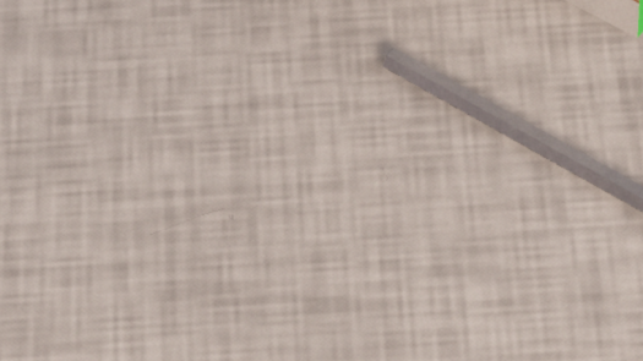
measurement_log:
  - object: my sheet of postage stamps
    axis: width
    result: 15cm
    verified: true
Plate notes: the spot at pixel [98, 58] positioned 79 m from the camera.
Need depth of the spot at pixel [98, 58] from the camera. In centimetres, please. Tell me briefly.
79 m can't be right. It looks like about 79.2cm.
